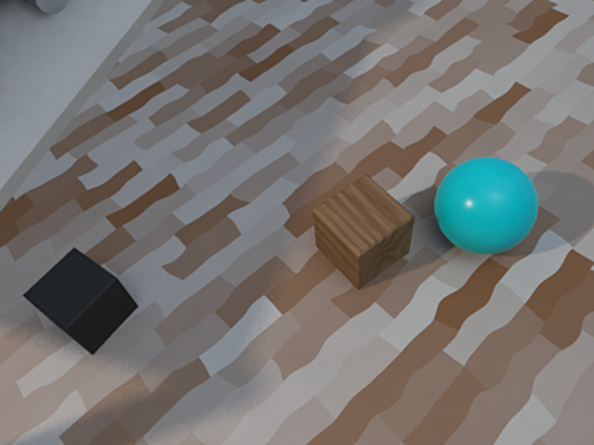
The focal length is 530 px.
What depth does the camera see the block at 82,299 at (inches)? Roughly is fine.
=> about 9 inches
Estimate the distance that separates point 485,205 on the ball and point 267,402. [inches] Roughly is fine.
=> about 5 inches
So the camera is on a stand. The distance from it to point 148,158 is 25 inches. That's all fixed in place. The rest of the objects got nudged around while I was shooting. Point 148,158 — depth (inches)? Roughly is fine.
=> 25 inches
